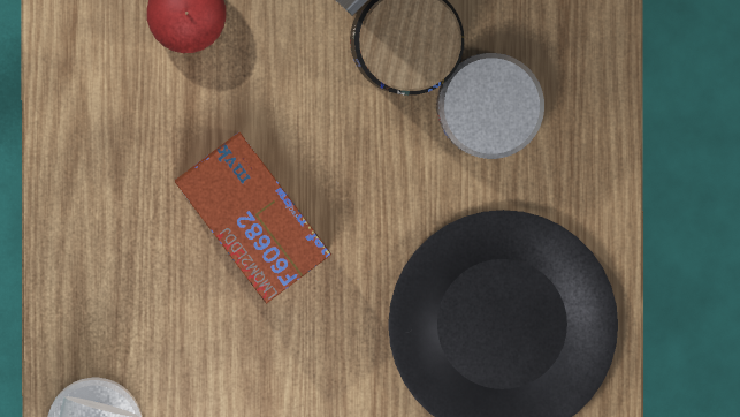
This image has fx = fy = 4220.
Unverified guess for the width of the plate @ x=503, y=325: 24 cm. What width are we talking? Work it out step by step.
Depth ≈ 340.9 cm
Endpoints: (422, 244), (584, 406)
Size in the image = √((584 - 422)² + (406 - 244)²) = 229 px
Real size = depth × size in the image / focal length = 340.9 × 229 / 4220 = 18.5 cm
